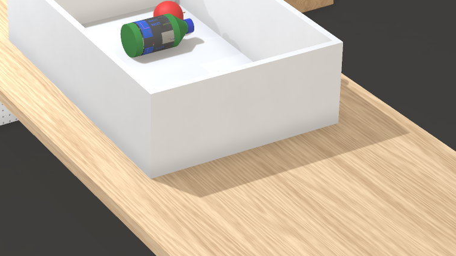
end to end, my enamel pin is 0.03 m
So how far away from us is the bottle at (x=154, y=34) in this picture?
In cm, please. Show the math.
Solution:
Actual size ≈ 15.1 cm
Opposite edges: (122, 42), (193, 24)
Size in pixels = √((193 - 122)² + (42 - 24)²) = 73 px
Focal length ≈ 1580 px
Depth = focal length · actual size / size in pixels = 1580 · 15.1 / 73 = 326.8 cm
